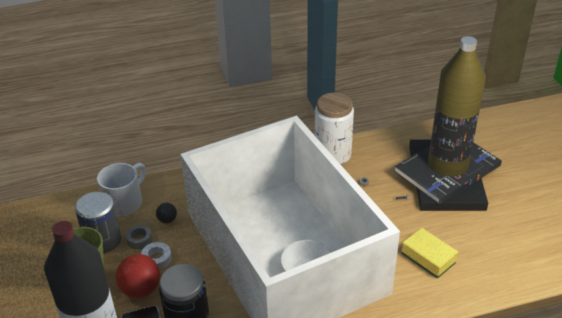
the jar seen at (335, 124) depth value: 1603 mm
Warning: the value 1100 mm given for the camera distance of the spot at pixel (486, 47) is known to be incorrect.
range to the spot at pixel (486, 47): 3512 mm
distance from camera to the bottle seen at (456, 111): 1482 mm
